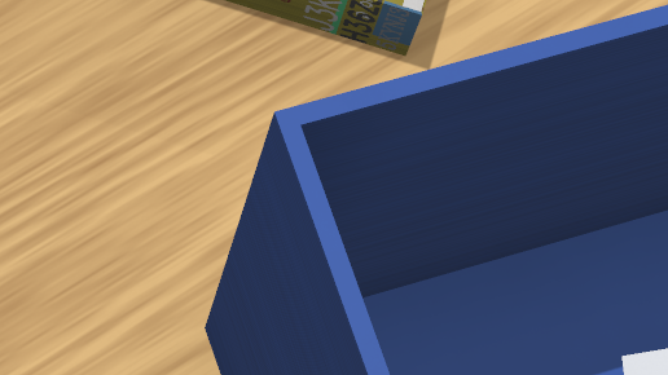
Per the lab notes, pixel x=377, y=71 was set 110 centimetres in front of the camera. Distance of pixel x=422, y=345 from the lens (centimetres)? The camera is 106.8 centimetres from pixel x=422, y=345.
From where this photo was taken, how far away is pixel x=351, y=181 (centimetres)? The camera is 95.7 centimetres from pixel x=351, y=181.
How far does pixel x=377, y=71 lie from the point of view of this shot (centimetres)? 110 centimetres, going by the figure you gave.
